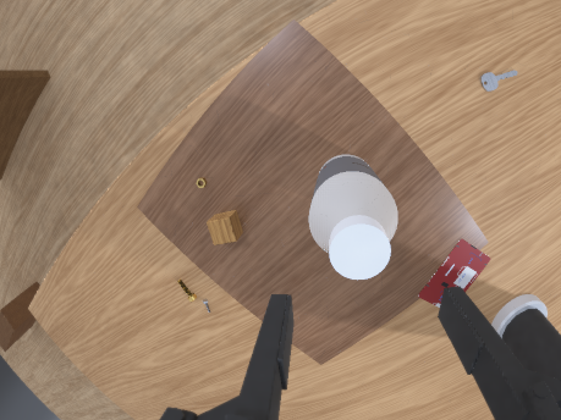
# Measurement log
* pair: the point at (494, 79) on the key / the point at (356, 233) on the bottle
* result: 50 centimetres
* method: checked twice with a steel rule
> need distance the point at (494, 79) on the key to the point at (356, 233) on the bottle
50 centimetres
